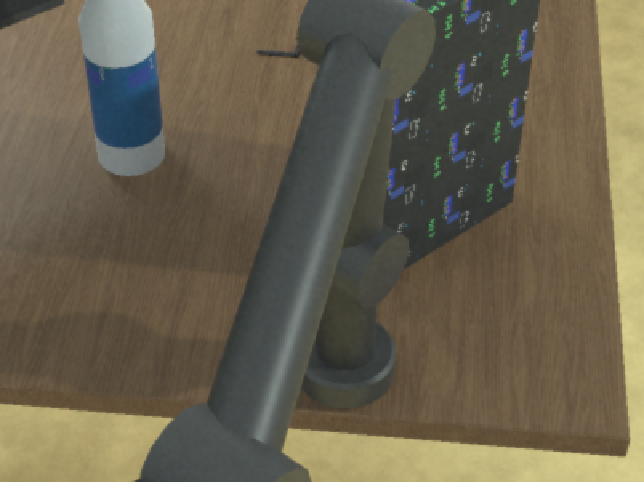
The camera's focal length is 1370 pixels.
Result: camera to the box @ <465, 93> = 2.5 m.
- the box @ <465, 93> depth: 2.5 m
